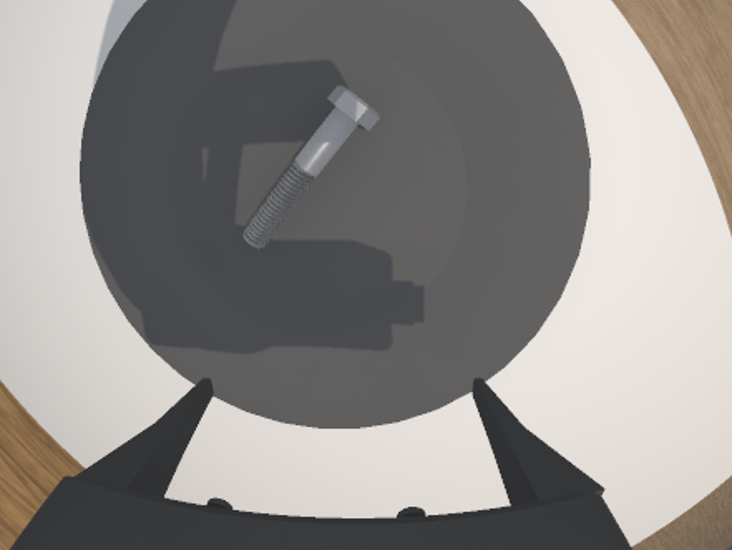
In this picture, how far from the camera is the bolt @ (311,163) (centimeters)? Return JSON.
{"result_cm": 14.2}
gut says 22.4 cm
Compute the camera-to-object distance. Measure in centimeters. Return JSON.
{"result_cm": 14.2}
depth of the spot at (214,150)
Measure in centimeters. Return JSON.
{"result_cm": 15.7}
